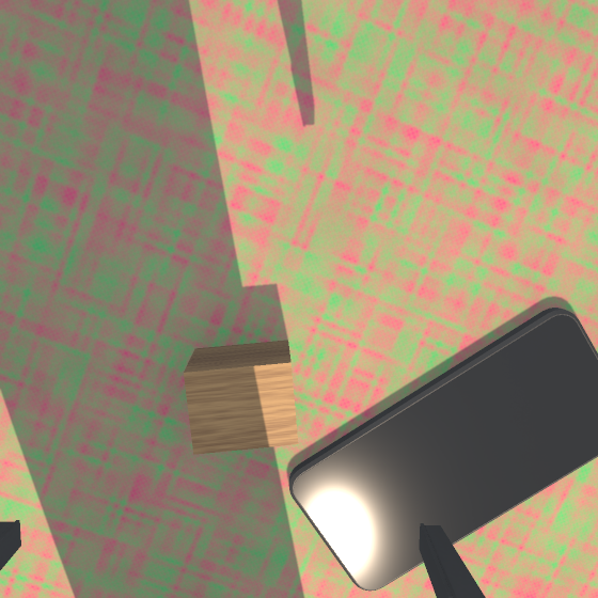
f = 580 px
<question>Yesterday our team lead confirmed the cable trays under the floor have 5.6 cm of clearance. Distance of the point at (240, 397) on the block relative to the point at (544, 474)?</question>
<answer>They're about 14.4 cm apart.</answer>
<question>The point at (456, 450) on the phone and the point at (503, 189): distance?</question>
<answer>roughly 11.5 cm</answer>
